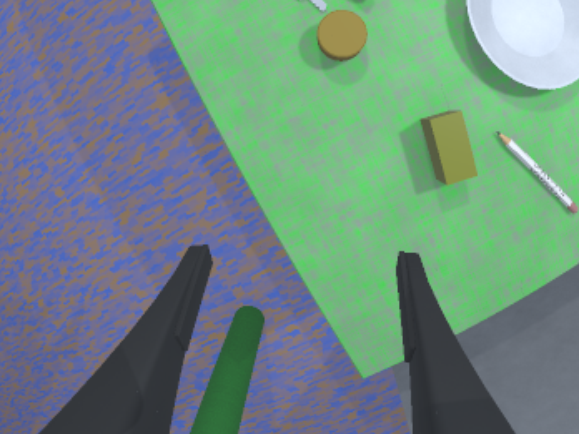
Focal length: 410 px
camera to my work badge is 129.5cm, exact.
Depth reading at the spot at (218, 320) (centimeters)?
118 centimetres

